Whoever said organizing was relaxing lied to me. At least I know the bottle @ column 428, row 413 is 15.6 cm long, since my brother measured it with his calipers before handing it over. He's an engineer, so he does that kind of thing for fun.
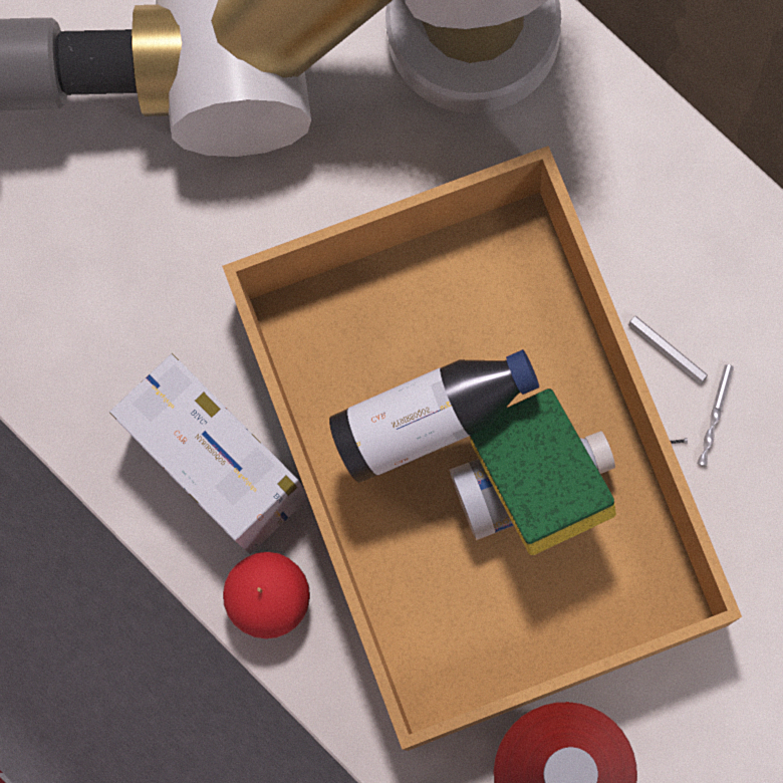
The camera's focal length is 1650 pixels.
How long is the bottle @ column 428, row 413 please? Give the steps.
True size ~ 15.6 cm, as given
No estimate is needed, so the answer is 15.6 cm.
